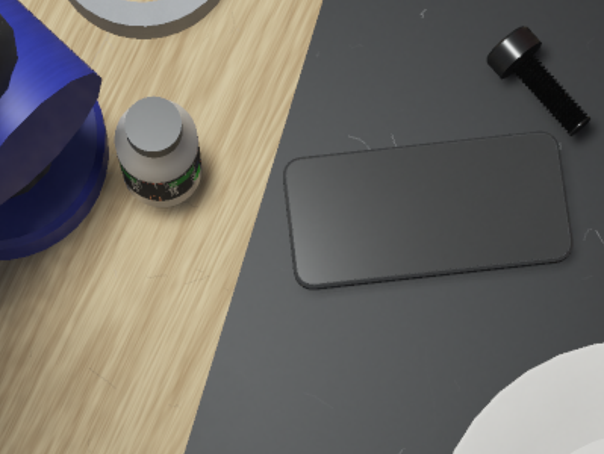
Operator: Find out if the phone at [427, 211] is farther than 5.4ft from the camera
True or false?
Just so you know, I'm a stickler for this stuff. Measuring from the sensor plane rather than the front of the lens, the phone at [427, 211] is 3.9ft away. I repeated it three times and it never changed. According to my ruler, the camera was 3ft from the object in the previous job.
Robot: False.
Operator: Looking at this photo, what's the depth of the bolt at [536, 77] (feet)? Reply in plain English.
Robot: Along the camera's viewing axis, the bolt at [536, 77] is 3.9ft out.
